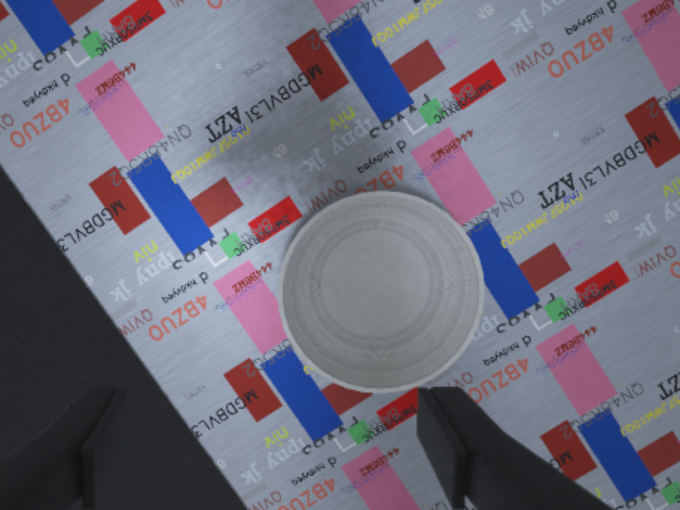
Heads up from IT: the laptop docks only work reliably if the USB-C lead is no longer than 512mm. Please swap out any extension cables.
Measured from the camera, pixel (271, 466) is 512mm away.
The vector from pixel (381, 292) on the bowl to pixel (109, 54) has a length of 231mm.
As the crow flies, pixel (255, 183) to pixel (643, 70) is 254mm.
